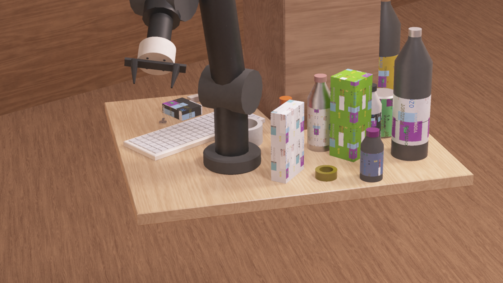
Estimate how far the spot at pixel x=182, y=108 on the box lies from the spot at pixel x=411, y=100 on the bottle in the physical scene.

0.64 metres

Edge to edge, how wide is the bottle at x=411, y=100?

0.09 metres

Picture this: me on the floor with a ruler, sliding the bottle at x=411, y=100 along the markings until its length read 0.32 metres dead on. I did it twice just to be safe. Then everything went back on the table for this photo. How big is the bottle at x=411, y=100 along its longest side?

0.32 metres

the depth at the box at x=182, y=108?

2.63 metres

